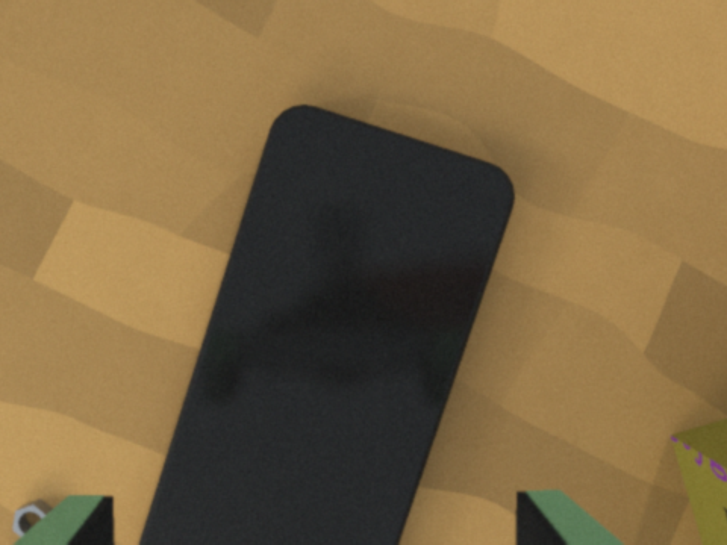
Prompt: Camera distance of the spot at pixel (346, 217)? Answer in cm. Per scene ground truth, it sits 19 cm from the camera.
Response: 19 cm.

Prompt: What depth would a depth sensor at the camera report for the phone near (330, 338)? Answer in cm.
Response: 19.2 cm.

